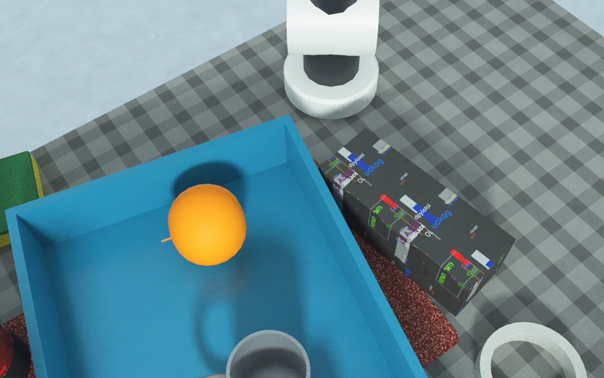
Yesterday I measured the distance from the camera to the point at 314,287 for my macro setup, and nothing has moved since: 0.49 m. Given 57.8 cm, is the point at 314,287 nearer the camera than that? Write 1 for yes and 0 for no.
1

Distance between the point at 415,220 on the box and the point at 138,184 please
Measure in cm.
I get 21.8 cm.

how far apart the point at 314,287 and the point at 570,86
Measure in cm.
Straight line: 32.2 cm.

